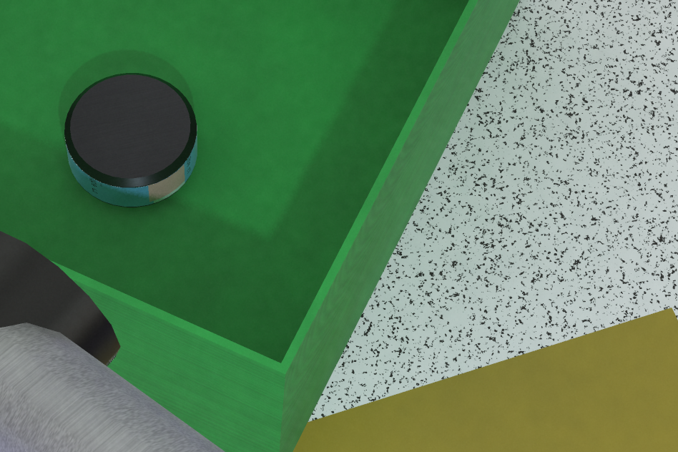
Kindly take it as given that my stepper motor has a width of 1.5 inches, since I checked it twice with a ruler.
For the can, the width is 3.3 inches.
